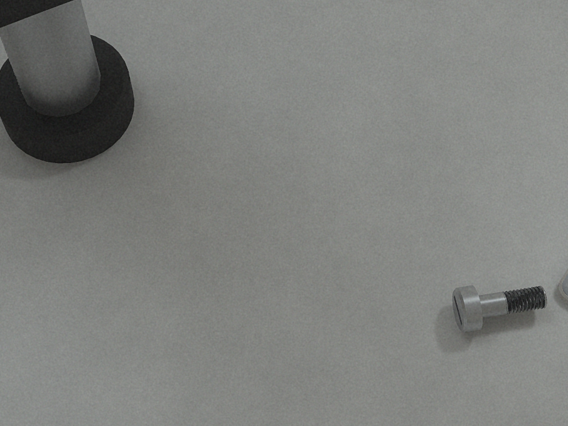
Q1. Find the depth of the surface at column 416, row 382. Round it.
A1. 70cm.

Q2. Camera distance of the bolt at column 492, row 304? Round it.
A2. 70cm.

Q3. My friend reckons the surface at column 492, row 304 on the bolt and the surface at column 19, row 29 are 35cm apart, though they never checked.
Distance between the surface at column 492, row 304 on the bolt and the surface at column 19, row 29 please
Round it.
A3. 36cm.

